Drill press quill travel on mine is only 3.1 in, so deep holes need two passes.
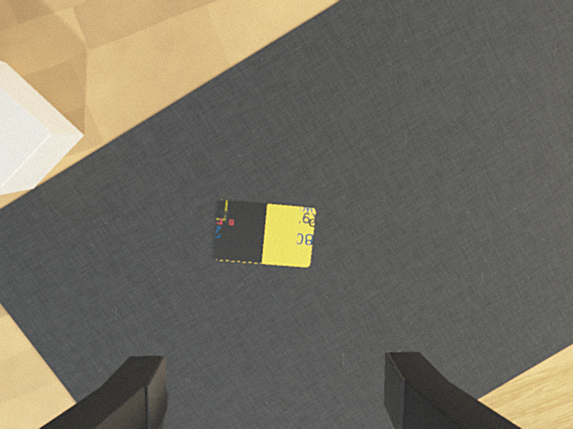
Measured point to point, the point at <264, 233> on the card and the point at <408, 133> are 6.1 in apart.
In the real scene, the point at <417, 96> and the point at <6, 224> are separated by 14.5 in, point to point.
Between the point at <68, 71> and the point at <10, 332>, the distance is 9.2 in.
